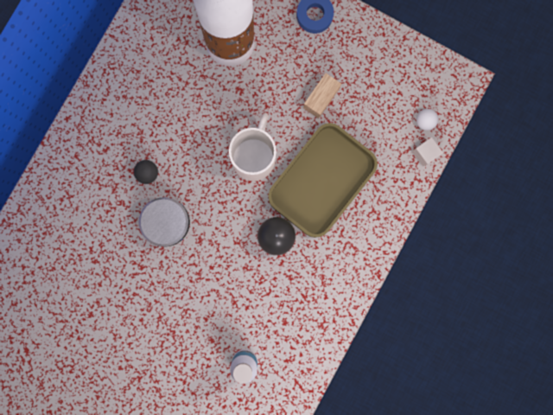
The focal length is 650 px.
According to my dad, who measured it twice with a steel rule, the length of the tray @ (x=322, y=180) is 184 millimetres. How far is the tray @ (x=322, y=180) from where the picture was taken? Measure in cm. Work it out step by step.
Actual size = 18.4 cm (from the question)
Opposite edges: (290, 221), (355, 139)
Size in the image = sqrt((355 - 290)**2 + (221 - 139)**2) = 105 px
Distance = focal length * actual size / size in the image = 650 * 18.4 / 105 = 113.9 cm
